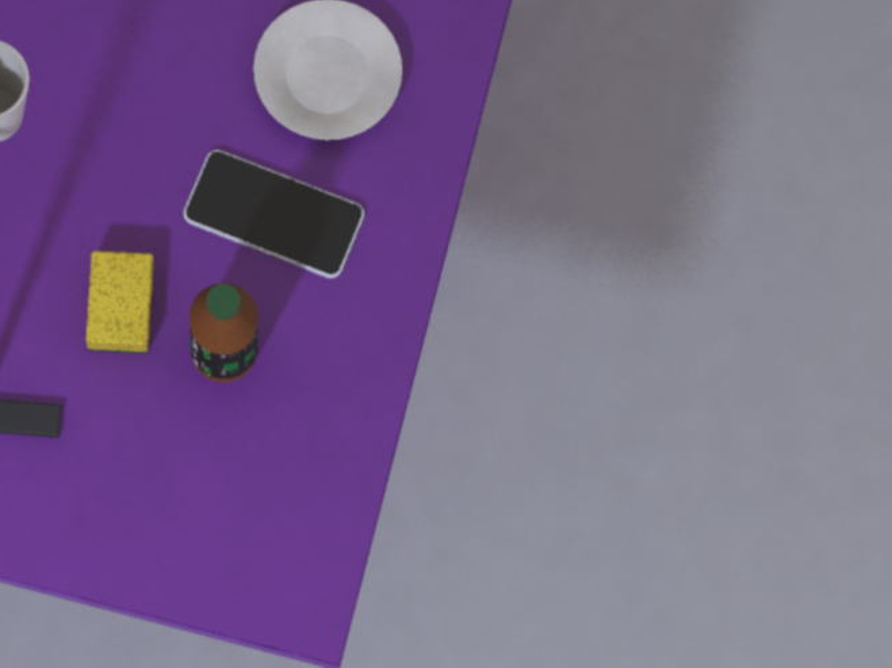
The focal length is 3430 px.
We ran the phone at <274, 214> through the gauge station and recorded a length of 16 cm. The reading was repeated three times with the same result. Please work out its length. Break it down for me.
Real span = 16.0 cm (your figure)
No estimate is needed, so the answer is 16.0 cm.
